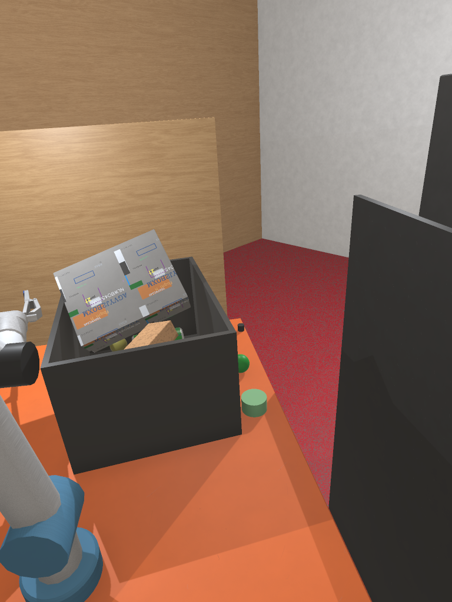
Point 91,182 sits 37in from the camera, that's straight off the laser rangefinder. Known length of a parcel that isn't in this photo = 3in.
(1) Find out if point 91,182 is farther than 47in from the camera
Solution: no
